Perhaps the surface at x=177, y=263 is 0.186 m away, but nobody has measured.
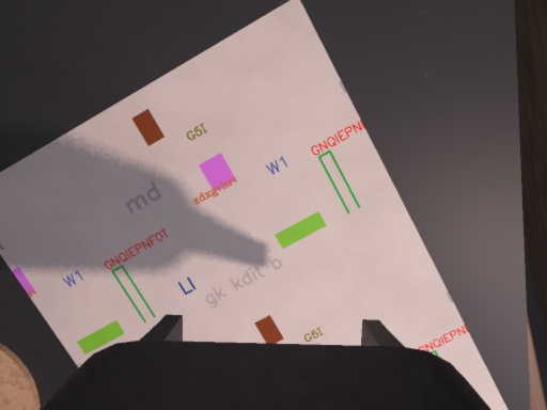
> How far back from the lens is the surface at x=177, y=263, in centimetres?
21.3 centimetres.
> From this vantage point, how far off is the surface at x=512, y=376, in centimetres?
22.4 centimetres.
